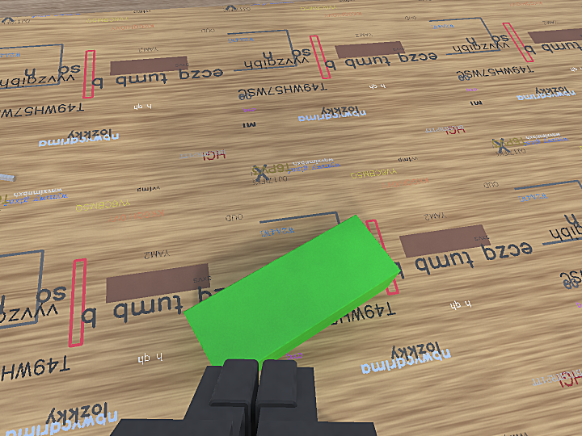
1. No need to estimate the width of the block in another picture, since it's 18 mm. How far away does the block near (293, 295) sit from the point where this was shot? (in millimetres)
232
